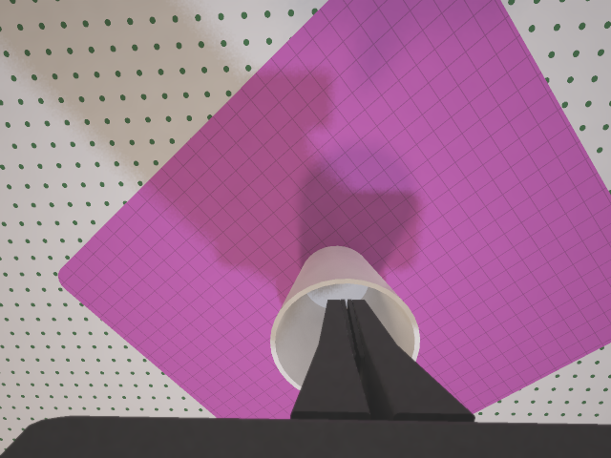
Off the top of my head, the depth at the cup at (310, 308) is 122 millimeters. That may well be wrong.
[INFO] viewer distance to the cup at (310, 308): 253 millimeters
